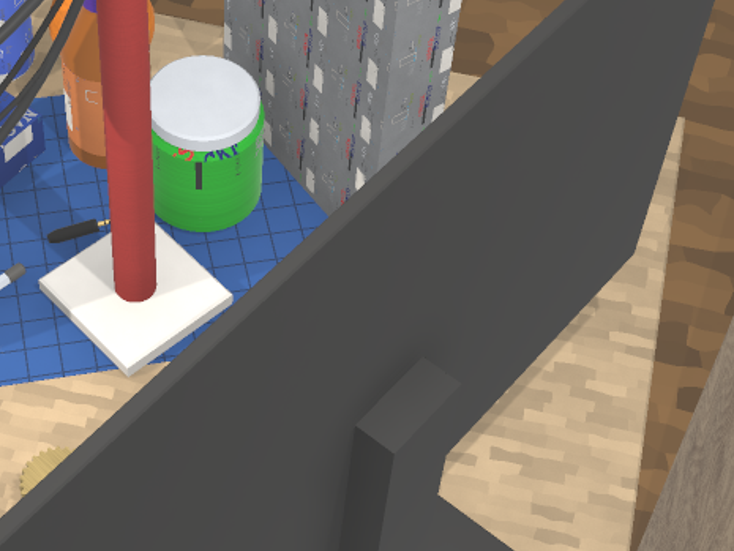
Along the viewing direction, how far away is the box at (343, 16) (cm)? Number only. 116.6
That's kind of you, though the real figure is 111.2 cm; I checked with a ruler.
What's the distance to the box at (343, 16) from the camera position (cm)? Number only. 111.2
